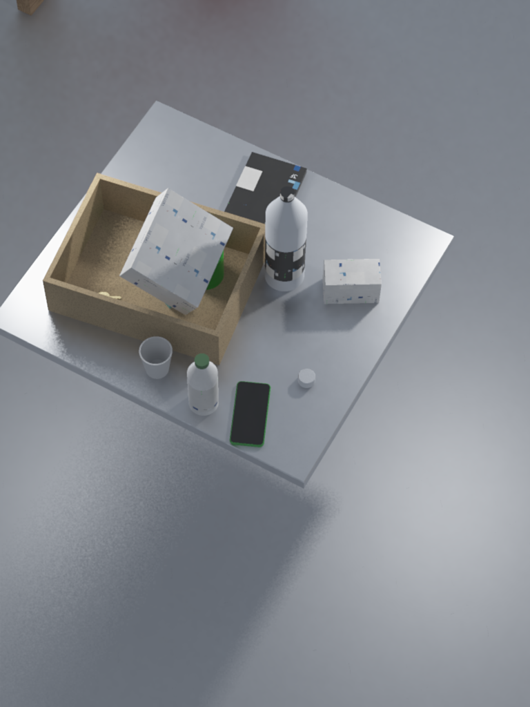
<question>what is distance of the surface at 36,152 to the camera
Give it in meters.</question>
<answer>Approximately 4.9 m.</answer>
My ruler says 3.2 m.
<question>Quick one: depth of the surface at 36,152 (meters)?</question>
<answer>3.2 m, as you mentioned.</answer>
